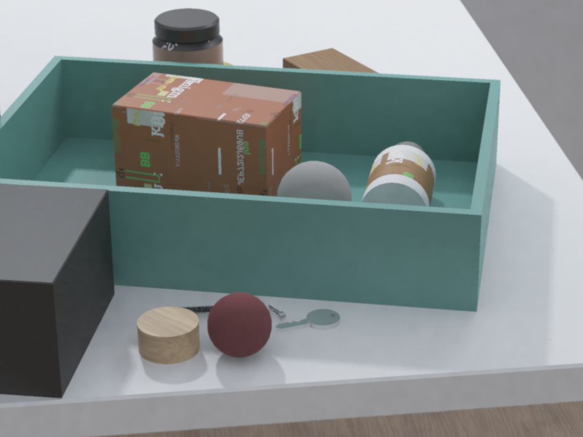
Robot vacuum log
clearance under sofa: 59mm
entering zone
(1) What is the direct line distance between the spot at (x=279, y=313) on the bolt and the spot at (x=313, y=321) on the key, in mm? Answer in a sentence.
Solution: From the spot at (x=279, y=313) on the bolt to the spot at (x=313, y=321) on the key it is 25mm.
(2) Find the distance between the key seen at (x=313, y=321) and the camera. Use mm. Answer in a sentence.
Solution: Along the camera's viewing axis, the key seen at (x=313, y=321) is 1092mm out.
